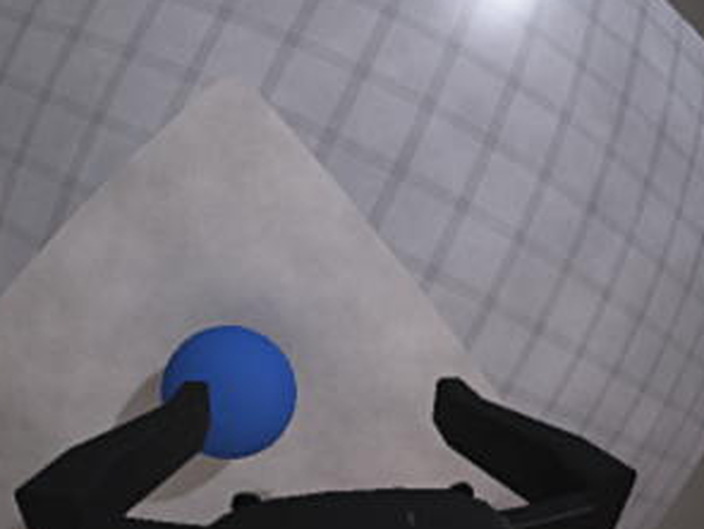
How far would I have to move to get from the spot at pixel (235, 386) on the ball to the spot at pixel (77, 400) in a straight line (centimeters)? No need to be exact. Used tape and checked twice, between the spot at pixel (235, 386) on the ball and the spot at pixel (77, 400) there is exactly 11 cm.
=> 11 cm
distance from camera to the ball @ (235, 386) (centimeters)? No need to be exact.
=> 14 cm
